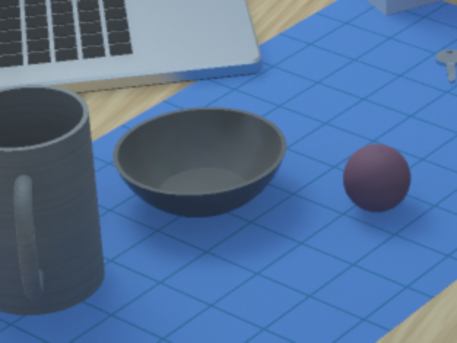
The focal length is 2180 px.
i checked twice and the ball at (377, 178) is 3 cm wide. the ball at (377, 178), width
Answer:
3 cm
